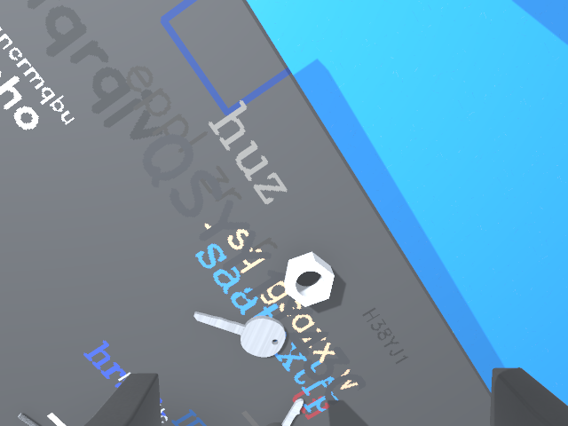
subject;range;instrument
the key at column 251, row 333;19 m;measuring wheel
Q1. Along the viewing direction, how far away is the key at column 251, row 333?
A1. About 0.278 m, going by the photo. Is 19 m a typo?

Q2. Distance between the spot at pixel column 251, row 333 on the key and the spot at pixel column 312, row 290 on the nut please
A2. About 0.047 m

